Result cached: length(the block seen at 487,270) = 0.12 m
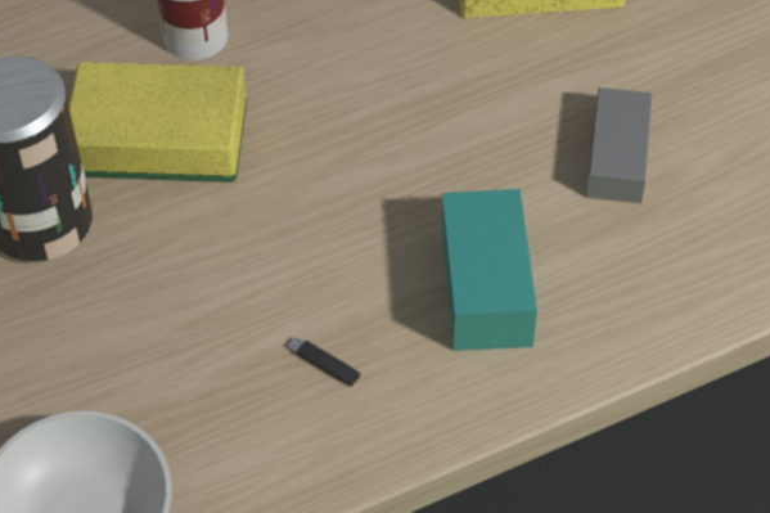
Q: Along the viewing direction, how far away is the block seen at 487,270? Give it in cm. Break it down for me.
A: Actual span = 12.0 cm (as stated)
Edge pixels: (481, 191), (497, 348)
Span in the image = √((497 − 481)² + (348 − 191)²) = 158 px
Focal length ≈ 1710 px
Distance from the camera = focal length × actual span ÷ span in the image = 1710 × 12.0 ÷ 158 = 129.9 cm
